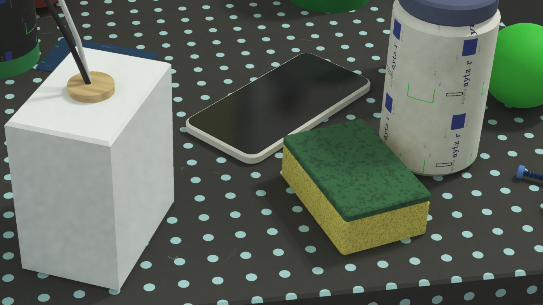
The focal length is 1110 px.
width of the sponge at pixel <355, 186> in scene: 70 millimetres
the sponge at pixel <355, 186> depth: 717 millimetres
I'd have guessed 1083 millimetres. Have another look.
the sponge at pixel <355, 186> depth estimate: 717 millimetres
